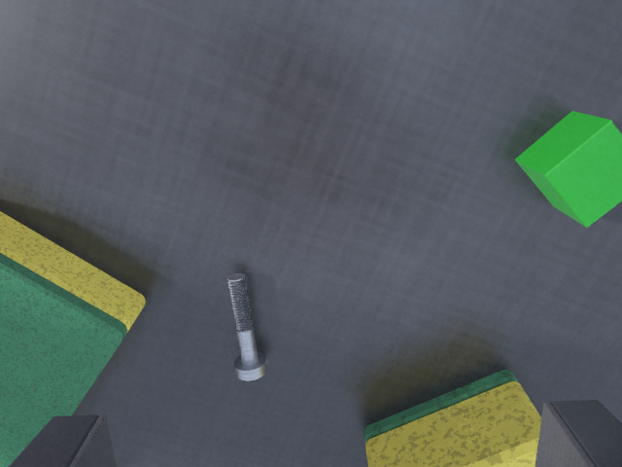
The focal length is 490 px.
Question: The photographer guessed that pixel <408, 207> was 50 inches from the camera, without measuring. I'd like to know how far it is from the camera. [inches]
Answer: Somewhere near 6.3 inches.

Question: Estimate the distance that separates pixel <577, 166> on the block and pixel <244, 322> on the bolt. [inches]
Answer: About 4.4 inches apart.

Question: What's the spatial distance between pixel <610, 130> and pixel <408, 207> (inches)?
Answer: Just about 2.3 inches.

